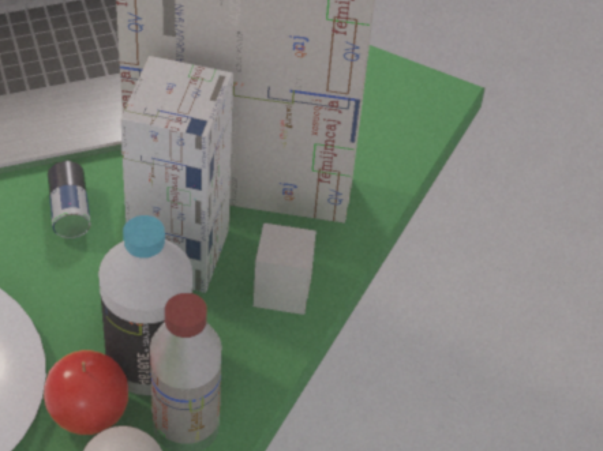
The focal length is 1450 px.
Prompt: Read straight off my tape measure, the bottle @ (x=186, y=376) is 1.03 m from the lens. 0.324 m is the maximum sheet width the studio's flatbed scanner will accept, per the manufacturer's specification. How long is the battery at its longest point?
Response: 0.067 m

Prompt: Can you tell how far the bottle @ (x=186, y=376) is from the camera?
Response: 1.03 m

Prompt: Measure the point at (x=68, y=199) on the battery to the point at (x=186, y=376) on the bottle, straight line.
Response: 0.261 m

